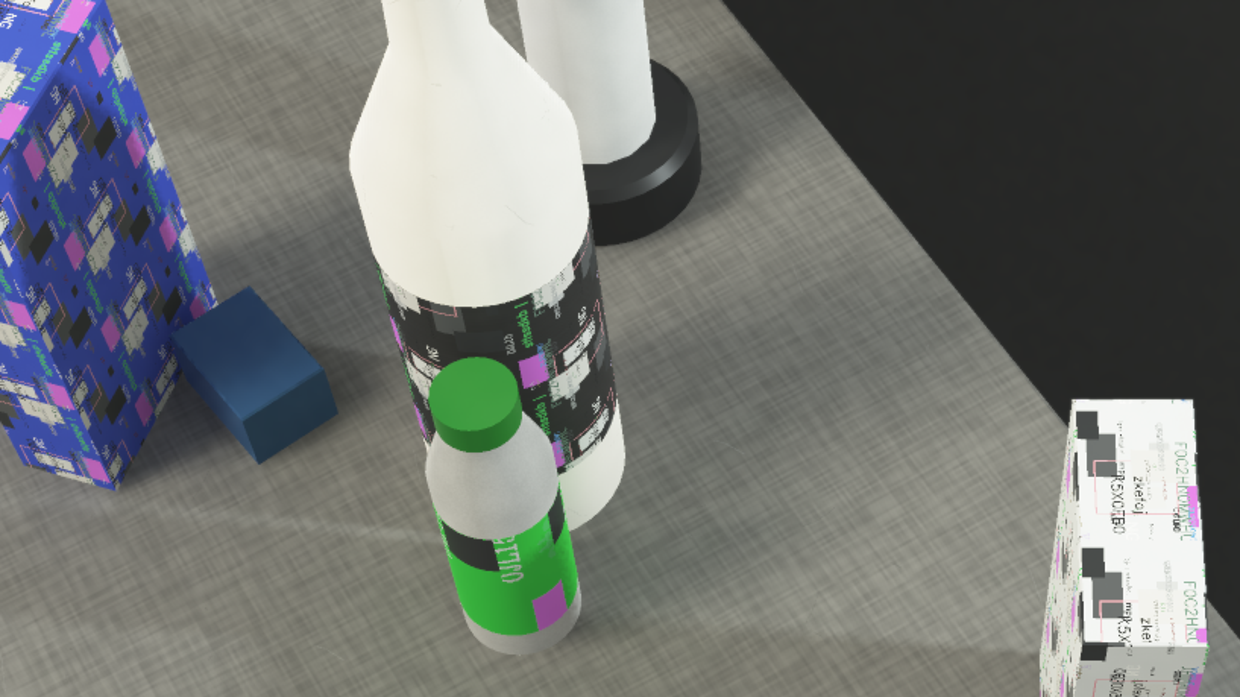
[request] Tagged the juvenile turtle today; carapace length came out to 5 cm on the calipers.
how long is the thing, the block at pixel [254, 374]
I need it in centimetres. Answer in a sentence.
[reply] It's about 6.2 centimetres long.
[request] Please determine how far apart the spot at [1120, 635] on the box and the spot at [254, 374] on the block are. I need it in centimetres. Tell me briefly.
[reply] About 39.5 centimetres apart.
